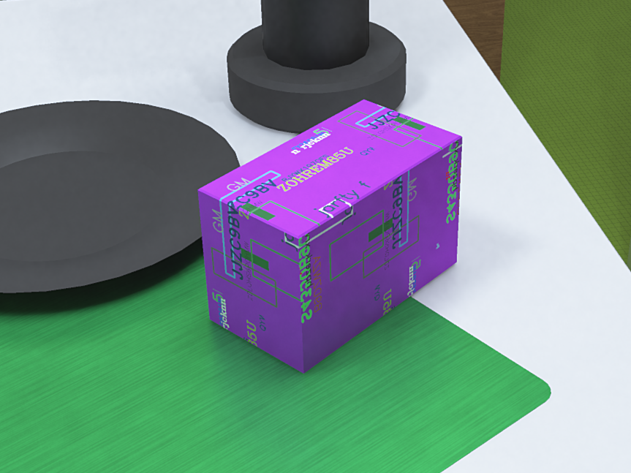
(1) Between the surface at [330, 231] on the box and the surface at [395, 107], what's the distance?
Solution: Close to 25.9cm.
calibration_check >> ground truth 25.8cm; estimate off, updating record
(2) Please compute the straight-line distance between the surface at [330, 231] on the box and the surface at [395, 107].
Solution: 25.8cm, going by the figure you gave.
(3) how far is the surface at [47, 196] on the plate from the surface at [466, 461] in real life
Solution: 30.8cm
